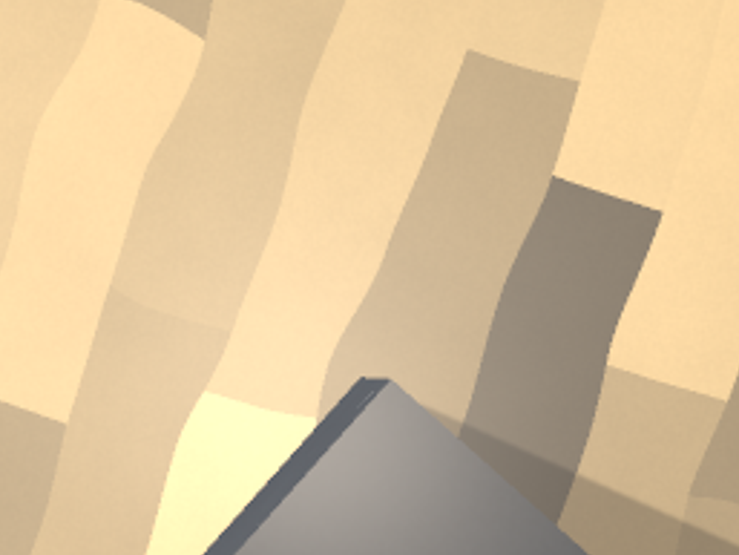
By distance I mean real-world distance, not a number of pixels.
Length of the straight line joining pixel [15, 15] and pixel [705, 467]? 12.5 cm
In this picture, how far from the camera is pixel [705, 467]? About 19.2 cm from the camera.
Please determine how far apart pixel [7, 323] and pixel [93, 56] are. 4.3 cm
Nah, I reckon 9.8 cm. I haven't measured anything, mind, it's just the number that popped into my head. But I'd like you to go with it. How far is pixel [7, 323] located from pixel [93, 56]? 4.3 cm
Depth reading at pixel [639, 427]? Approximately 19.2 cm.
